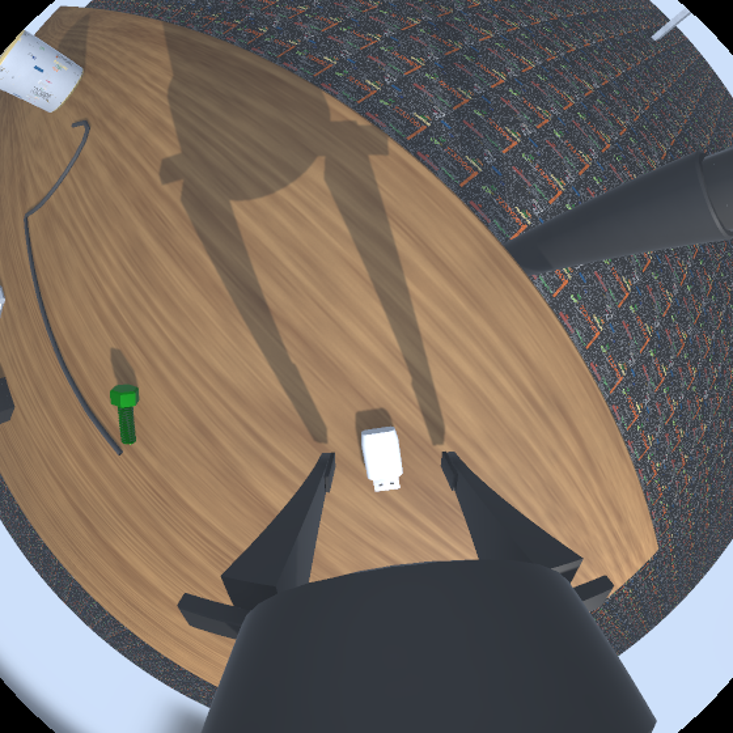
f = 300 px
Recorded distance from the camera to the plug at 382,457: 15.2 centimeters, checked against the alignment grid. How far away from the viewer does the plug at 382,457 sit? 15.2 centimeters
